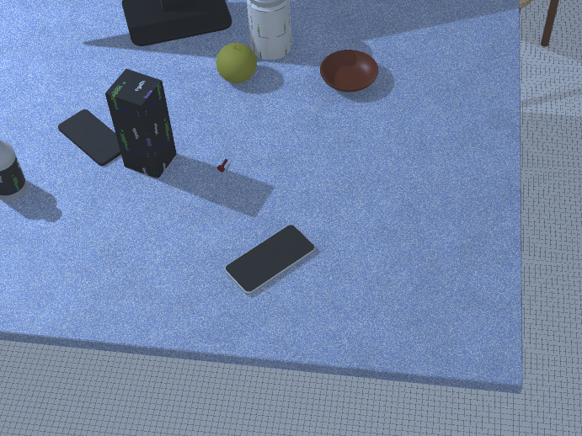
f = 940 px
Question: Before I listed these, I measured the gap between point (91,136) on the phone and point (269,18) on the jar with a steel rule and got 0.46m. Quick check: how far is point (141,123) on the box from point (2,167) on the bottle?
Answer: 0.29m

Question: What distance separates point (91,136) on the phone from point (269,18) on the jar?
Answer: 0.46m

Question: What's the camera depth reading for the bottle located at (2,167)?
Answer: 1.85m

